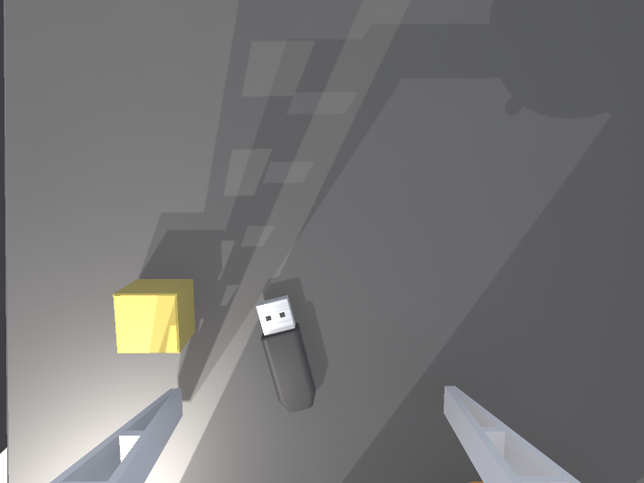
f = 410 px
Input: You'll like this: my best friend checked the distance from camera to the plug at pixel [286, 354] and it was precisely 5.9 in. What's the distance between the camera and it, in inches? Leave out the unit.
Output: 5.9
